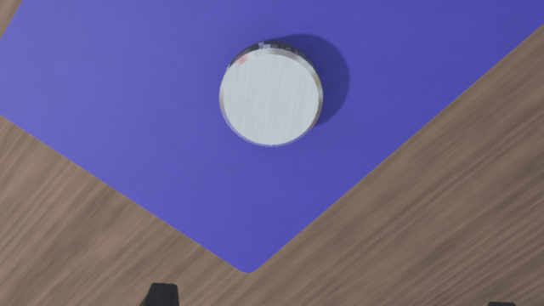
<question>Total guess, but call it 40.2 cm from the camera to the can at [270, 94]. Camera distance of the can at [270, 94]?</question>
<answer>approx. 31 cm</answer>
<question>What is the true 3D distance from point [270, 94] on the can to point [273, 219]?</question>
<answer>approx. 15.4 cm</answer>
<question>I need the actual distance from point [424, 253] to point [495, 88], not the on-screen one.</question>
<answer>approx. 19.4 cm</answer>
